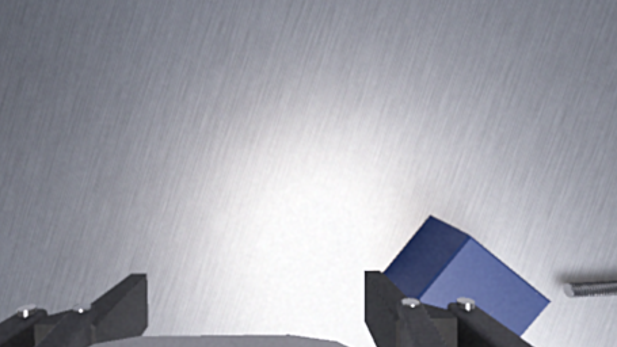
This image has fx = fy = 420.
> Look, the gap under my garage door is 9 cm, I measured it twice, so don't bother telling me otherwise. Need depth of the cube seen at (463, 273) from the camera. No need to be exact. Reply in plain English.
The cube seen at (463, 273) is at a depth of 19 cm.
